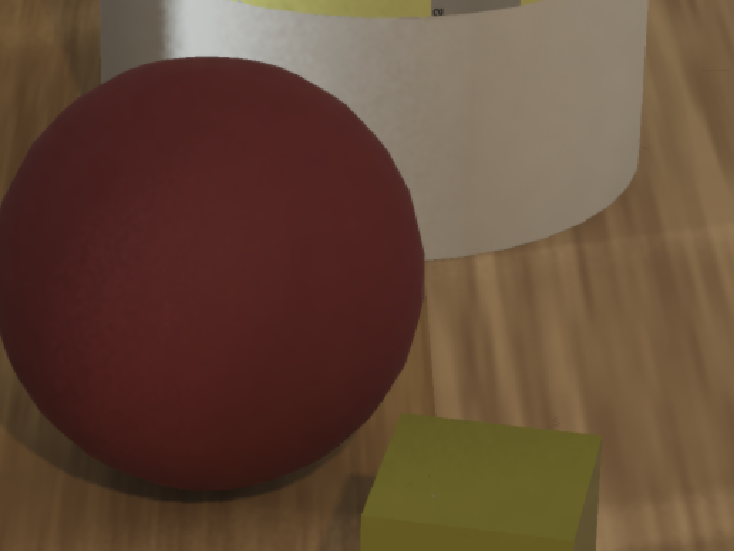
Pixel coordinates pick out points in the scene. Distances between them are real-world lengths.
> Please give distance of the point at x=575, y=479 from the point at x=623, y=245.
Around 118 millimeters.
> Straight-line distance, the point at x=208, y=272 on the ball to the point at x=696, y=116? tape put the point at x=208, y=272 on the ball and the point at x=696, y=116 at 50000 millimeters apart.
About 167 millimeters, going by the photo. Is 50000 millimeters a typo?
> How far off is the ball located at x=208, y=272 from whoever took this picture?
The camera is 393 millimeters from the ball located at x=208, y=272.
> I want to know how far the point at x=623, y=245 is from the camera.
Depth: 495 millimeters.
